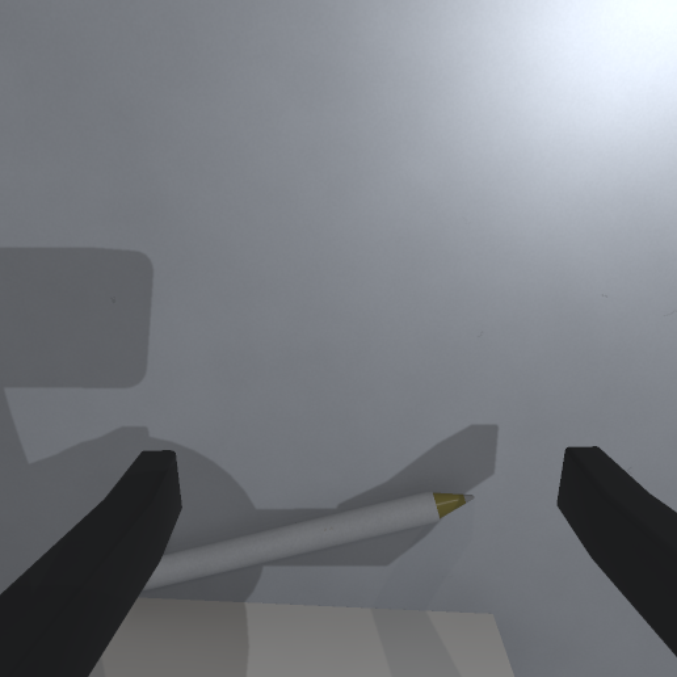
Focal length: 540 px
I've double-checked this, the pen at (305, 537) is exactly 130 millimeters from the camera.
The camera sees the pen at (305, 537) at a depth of 130 millimeters.
